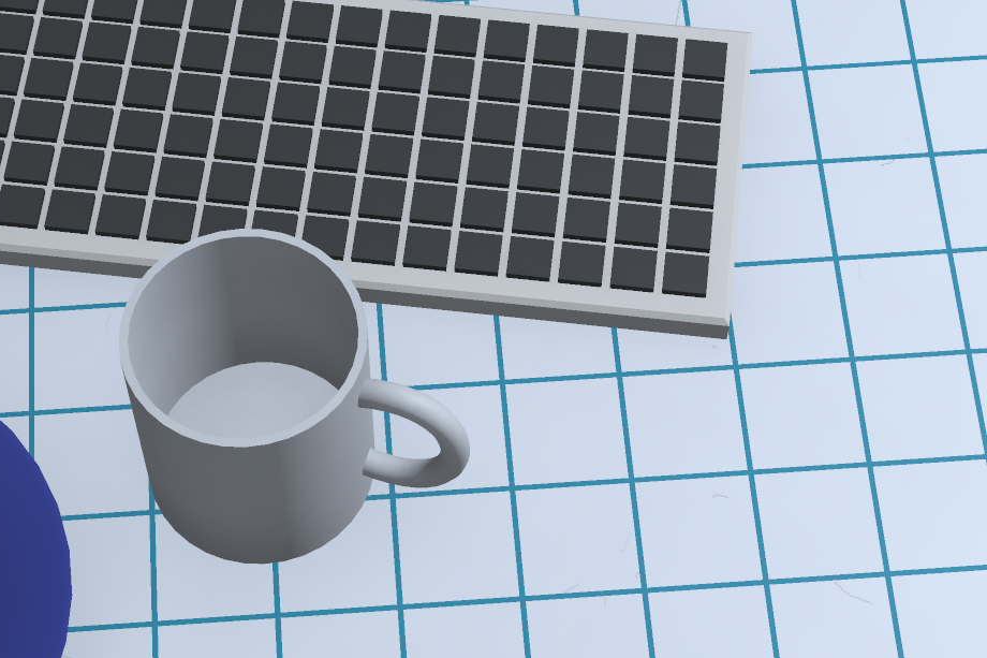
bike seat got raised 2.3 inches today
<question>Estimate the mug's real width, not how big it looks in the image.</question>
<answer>3.5 inches</answer>
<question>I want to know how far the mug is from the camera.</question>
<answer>36.8 inches</answer>
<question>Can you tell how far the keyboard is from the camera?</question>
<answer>38 inches</answer>
